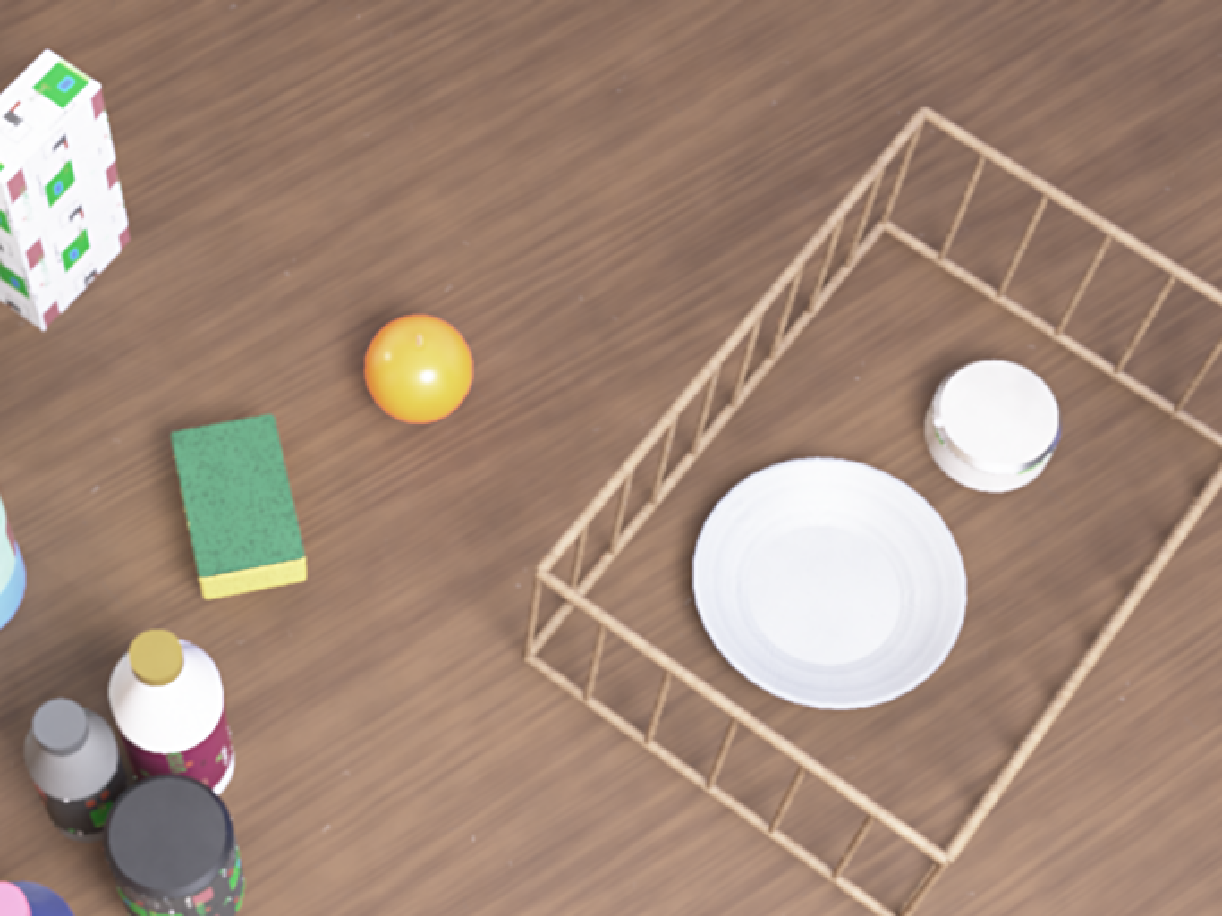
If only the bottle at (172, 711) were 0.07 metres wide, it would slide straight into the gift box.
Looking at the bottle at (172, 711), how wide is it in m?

0.06 metres

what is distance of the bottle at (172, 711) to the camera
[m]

1.29 metres

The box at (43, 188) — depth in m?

1.43 metres

